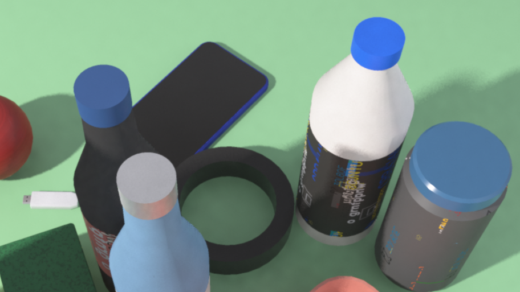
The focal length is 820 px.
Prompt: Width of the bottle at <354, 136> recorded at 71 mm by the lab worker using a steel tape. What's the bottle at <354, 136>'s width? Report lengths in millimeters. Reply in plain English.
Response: 71 mm

